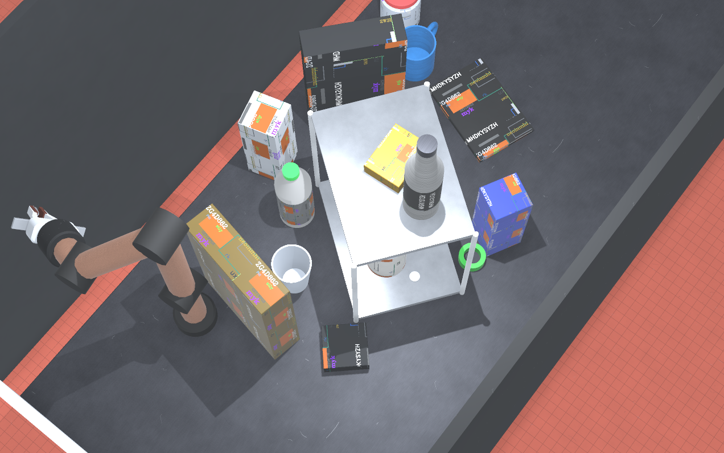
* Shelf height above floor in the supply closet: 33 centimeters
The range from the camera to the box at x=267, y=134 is 212 centimeters.
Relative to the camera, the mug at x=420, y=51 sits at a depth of 241 centimeters.
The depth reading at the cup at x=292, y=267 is 225 centimeters.
